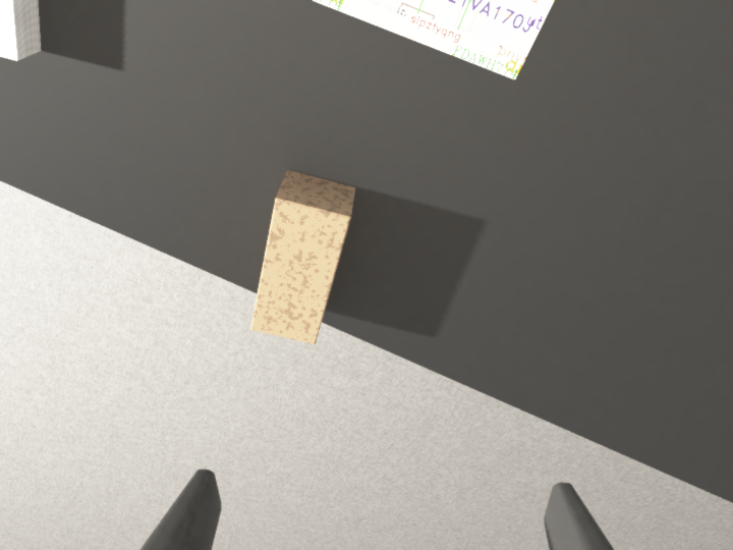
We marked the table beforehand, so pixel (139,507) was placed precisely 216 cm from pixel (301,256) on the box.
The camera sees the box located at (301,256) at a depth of 29 cm.
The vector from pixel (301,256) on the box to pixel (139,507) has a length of 216 cm.
